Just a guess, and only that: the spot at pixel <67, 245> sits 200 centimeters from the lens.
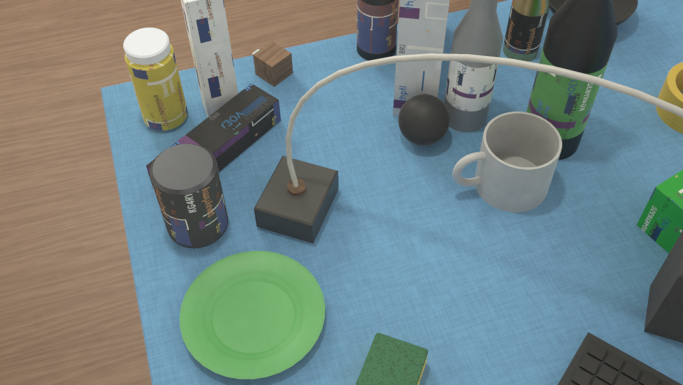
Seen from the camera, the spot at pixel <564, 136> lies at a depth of 95.6 centimeters.
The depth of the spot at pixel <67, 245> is 187.5 centimeters.
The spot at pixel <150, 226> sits 93.2 centimeters from the camera.
